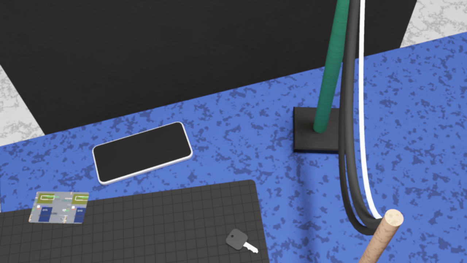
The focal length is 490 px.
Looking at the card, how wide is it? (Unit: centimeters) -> 5.2 centimeters
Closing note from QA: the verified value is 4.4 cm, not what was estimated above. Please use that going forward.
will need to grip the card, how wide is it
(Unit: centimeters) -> 4.4 centimeters
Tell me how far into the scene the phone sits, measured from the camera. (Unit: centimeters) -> 69.3 centimeters
